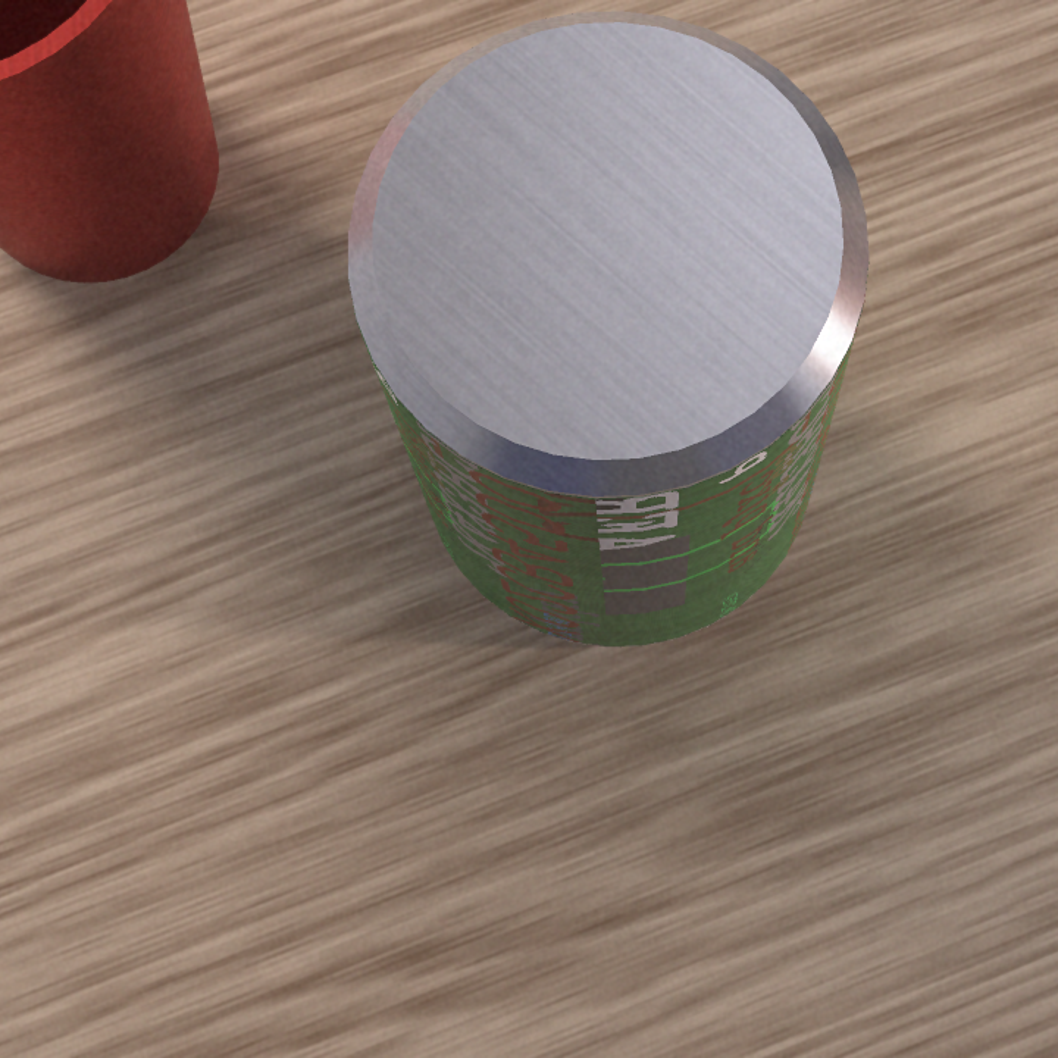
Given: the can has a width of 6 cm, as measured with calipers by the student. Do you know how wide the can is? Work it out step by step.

Real size = 6.0 cm (from the question)
Answer: 6.0 cm
